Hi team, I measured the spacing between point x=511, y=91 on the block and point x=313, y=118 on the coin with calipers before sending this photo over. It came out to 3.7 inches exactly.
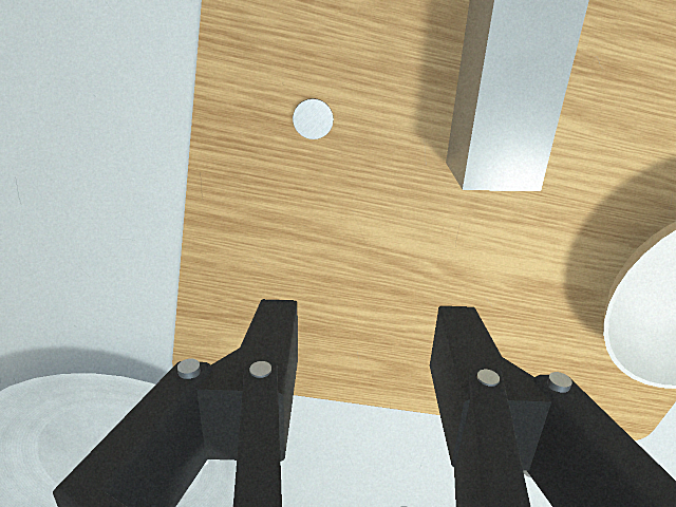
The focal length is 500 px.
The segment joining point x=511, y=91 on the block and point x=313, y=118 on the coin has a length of 3.7 inches.
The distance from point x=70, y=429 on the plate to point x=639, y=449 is 14.8 inches.
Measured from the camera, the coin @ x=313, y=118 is 9.9 inches away.
